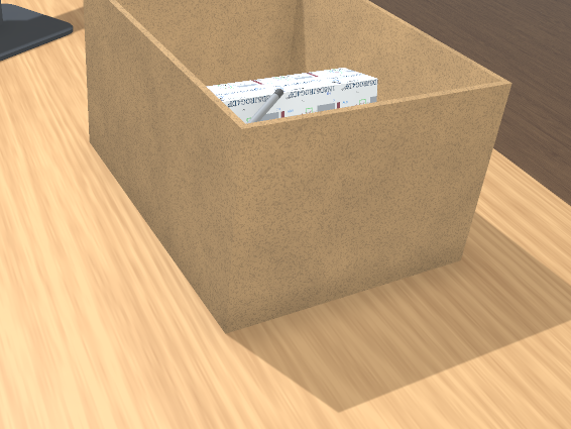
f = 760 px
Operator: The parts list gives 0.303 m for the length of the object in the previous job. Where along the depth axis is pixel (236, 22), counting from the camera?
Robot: Approx. 1.015 m
